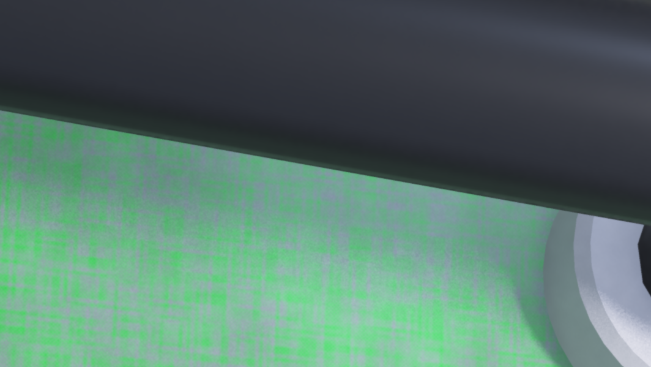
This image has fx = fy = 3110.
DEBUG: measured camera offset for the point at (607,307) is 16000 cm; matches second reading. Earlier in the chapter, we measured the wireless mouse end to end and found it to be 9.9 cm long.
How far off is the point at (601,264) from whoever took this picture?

94.8 cm or so.

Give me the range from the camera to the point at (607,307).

About 94.4 cm, going by the photo. Is 16000 cm a typo?

